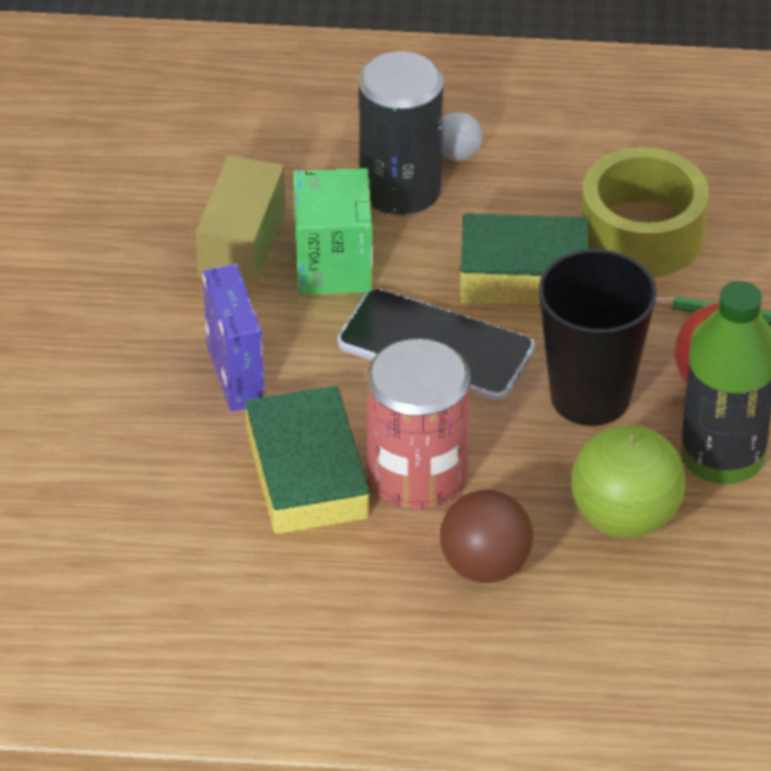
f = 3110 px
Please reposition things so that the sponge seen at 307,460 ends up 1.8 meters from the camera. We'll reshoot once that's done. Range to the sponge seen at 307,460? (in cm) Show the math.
True span ~ 7.4 cm
Edge pixels: (257, 471), (355, 446)
Span in pixels = sqrt((355 - 257)**2 + (471 - 446)**2) = 101 px
Depth = focal length * true span / span in pixels = 3110 * 7.4 / 101 = 227.9 cm
